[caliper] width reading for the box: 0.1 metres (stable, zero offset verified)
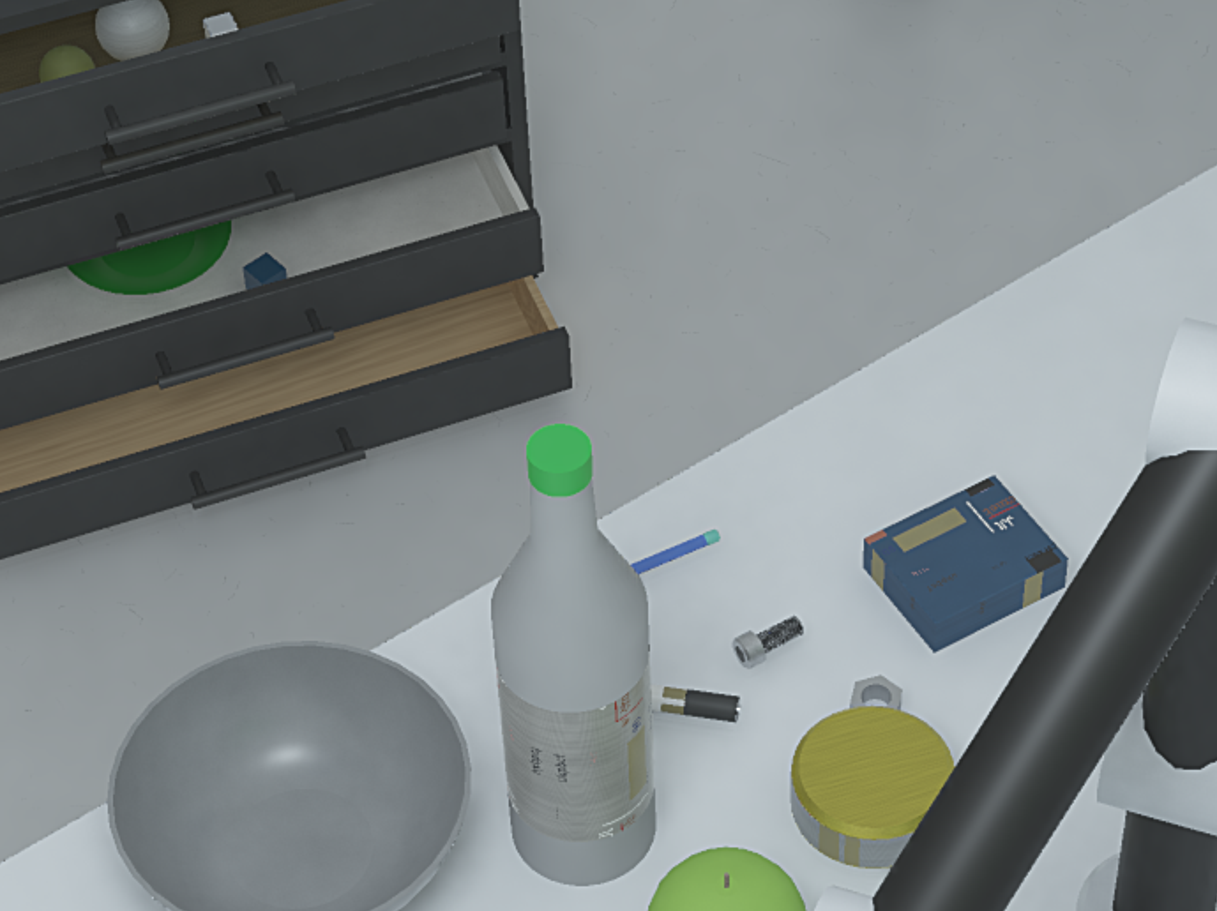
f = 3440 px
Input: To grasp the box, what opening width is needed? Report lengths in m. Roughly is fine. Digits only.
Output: 0.1
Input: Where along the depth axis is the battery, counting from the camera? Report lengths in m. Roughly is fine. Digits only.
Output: 2
